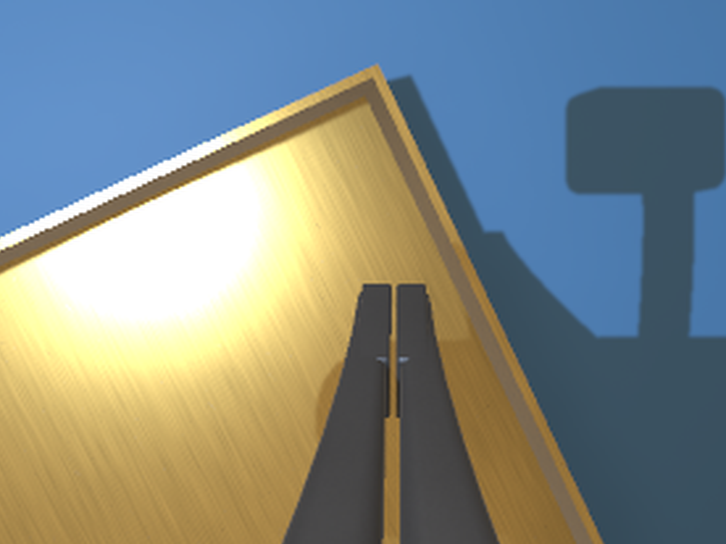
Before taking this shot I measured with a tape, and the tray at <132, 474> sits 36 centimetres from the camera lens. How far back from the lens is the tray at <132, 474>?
36 centimetres
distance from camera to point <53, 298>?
35 centimetres
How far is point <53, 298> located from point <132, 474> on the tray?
10 centimetres
